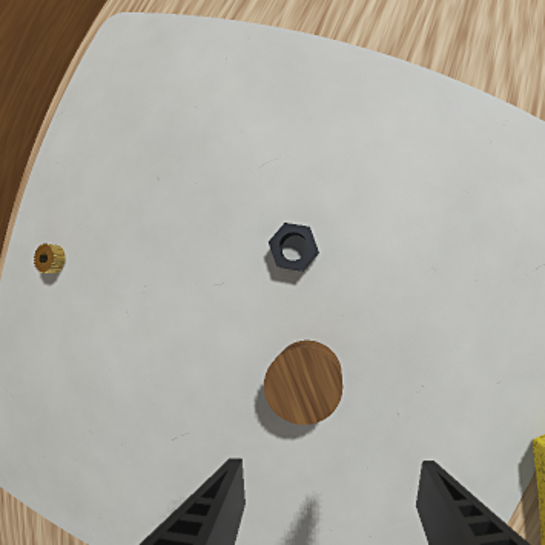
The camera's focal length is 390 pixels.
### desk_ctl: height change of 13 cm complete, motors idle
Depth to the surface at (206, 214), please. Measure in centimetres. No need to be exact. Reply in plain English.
The scene depth at the surface at (206, 214) is 25 cm.

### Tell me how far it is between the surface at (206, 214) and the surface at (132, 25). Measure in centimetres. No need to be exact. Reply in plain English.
Going straight from the surface at (206, 214) to the surface at (132, 25) covers 19 cm.

